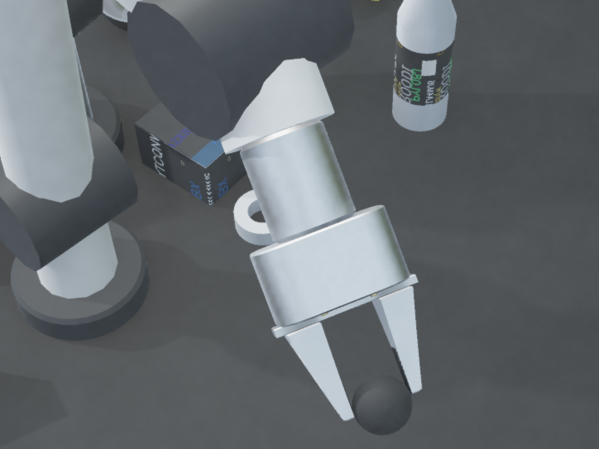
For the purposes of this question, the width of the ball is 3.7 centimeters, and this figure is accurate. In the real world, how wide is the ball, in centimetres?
3.7

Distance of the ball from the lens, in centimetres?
71

